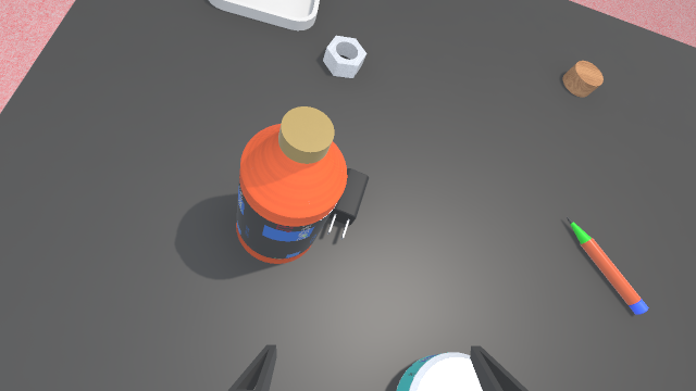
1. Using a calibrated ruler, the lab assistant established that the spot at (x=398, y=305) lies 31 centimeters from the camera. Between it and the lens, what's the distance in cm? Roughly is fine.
31
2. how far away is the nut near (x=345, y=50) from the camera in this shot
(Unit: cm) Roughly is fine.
39
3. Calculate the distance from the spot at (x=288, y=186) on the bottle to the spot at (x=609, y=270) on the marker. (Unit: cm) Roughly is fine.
31
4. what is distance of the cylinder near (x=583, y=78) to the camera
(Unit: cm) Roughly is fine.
45
